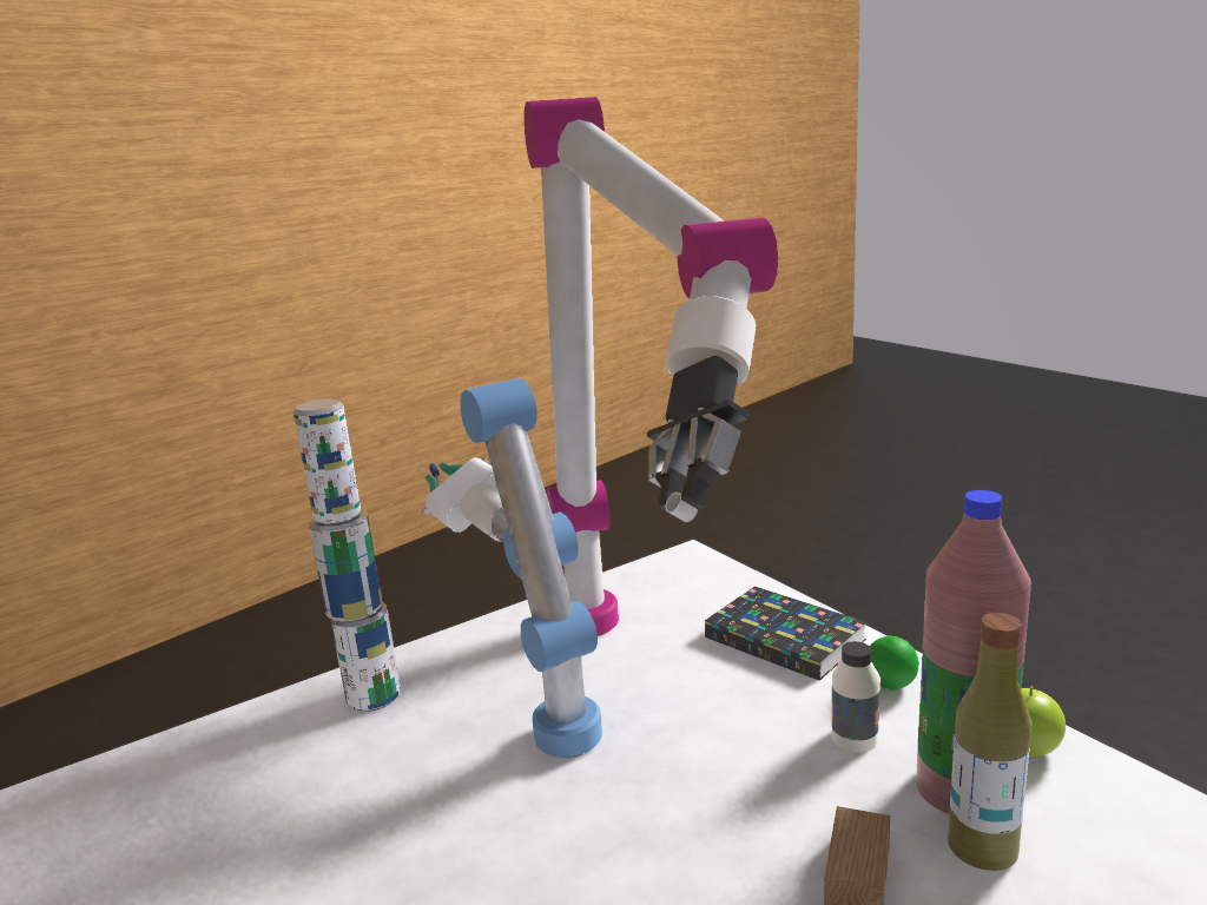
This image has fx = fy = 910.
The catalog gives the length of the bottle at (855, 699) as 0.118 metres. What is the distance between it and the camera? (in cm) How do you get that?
True size ≈ 11.8 cm, as given
Endpoints: (854, 751), (857, 641)
Size in the image = √((857 - 854)² + (751 - 641)²) = 110 px
Distance from the camera = focal length · true size / size in the image = 910 · 11.8 / 110 = 97.6 cm
